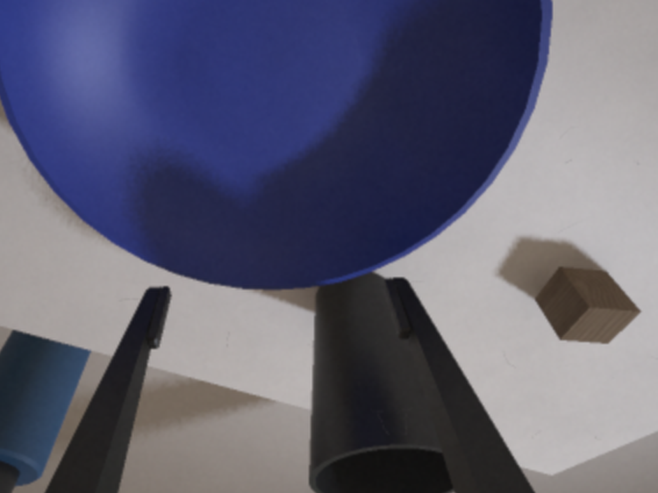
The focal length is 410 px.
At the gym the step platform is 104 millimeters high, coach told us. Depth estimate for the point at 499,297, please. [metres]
Depth: 0.287 m.
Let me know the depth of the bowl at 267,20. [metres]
Maybe 0.149 m.
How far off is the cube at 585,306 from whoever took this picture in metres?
Around 0.253 m.
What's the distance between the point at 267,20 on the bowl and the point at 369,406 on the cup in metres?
Approximately 0.164 m.
